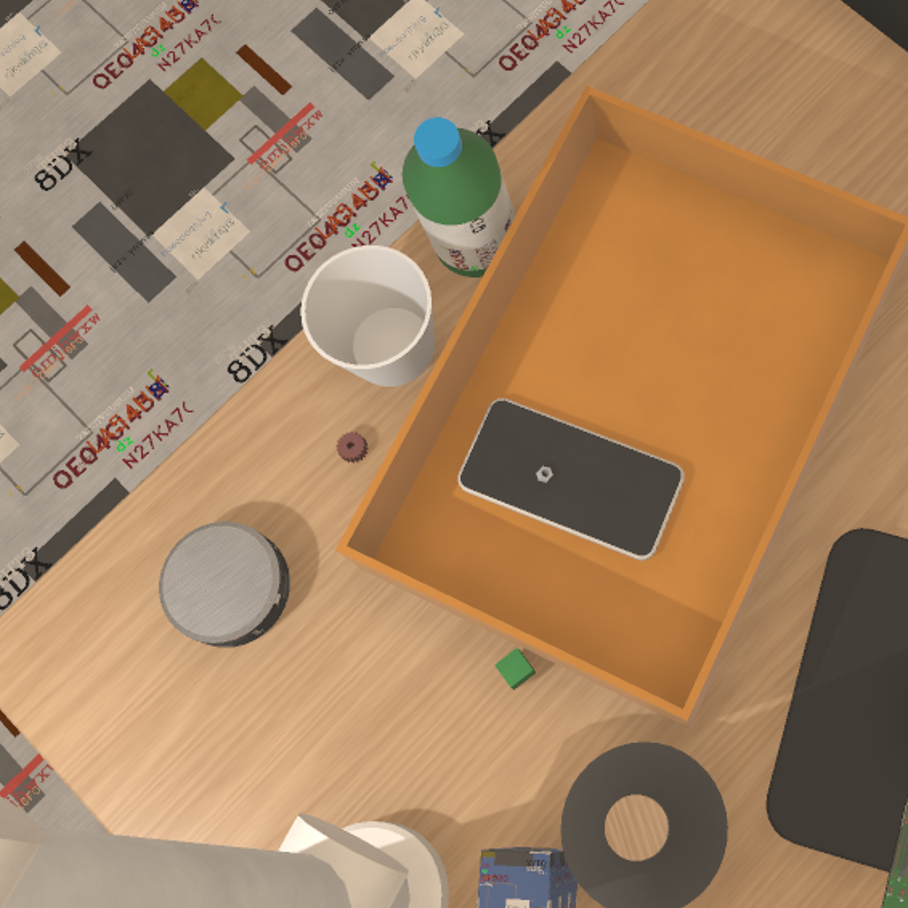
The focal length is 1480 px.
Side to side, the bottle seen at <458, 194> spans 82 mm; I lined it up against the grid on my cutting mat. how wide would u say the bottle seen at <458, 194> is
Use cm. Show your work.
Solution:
Real span = 8.2 cm, as given
Answer: 8.2 cm
